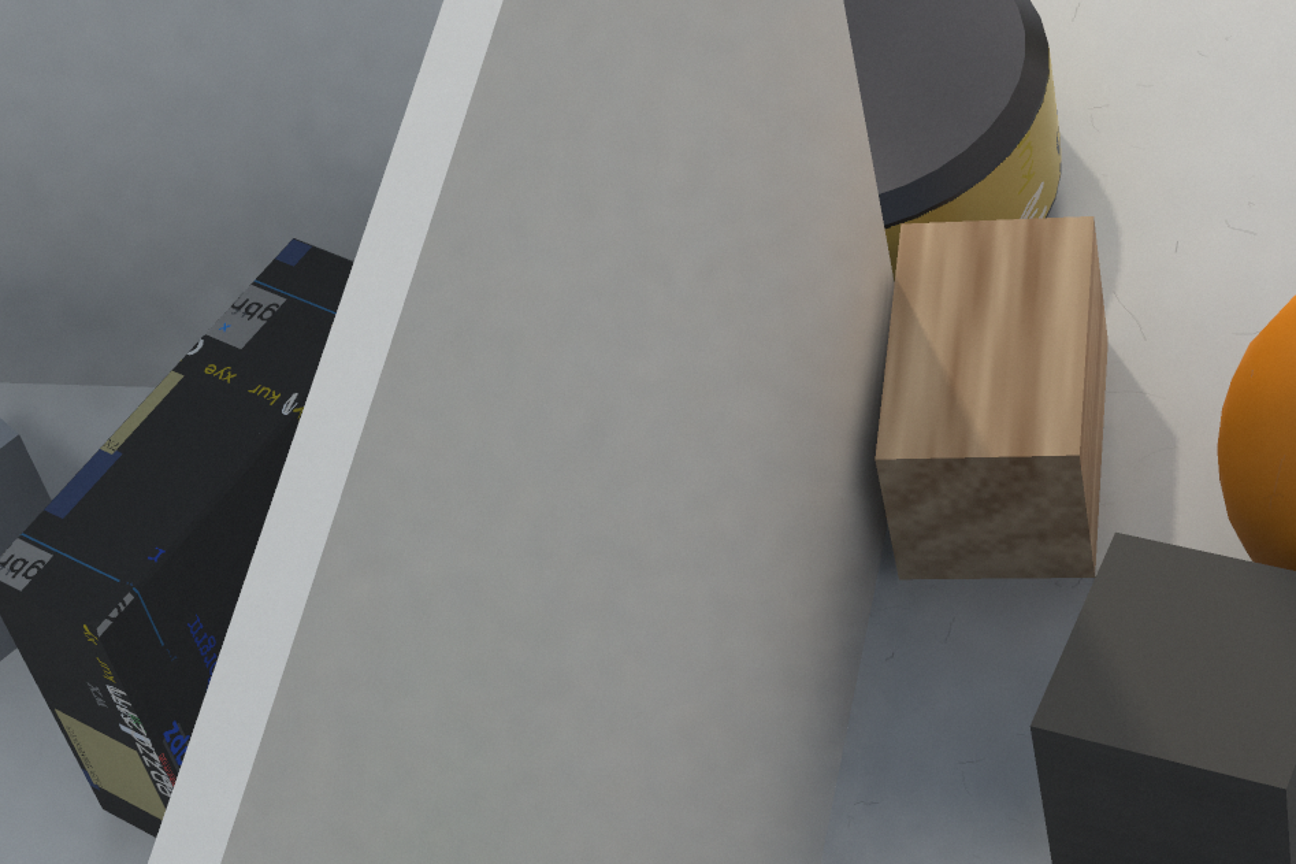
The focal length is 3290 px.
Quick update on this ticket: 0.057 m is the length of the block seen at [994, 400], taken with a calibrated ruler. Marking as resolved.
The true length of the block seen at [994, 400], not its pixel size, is 0.057 m.
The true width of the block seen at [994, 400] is 0.036 m.
